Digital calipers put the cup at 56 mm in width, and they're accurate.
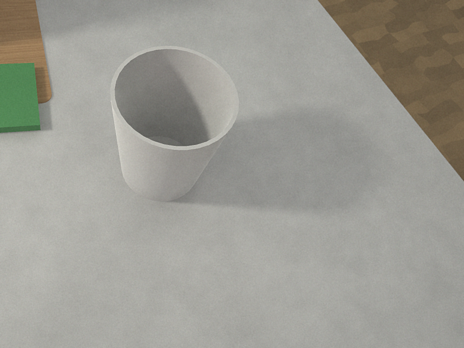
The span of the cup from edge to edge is 56 mm.
